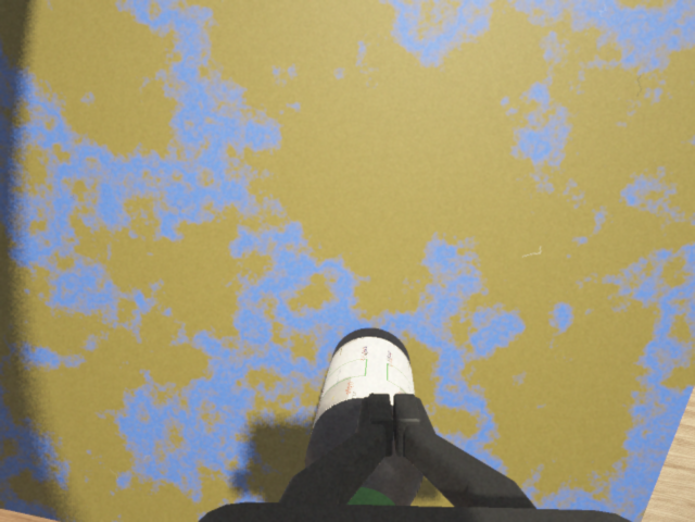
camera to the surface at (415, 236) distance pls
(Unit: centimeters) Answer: 24.8 centimetres from the camera.
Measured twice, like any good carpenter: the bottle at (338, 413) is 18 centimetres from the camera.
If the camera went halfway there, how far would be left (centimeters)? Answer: That would be 9 centimetres.
